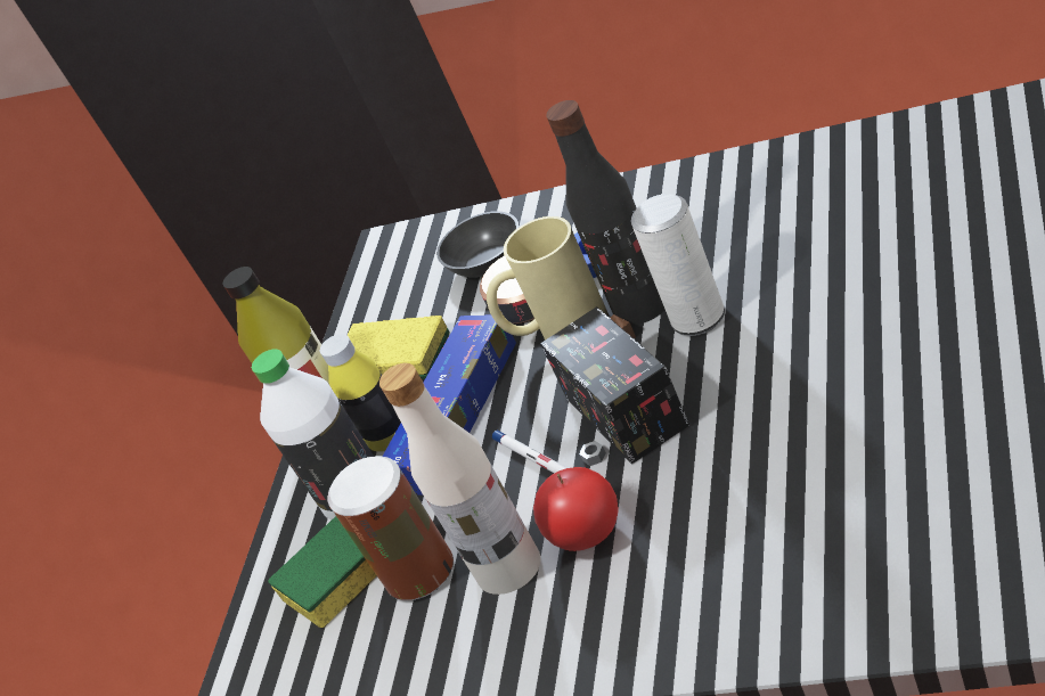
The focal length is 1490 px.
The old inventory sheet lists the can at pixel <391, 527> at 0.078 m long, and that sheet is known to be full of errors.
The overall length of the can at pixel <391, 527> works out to 0.132 m.
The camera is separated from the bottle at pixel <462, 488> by 1.18 m.
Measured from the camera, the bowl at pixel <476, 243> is 1.633 m away.
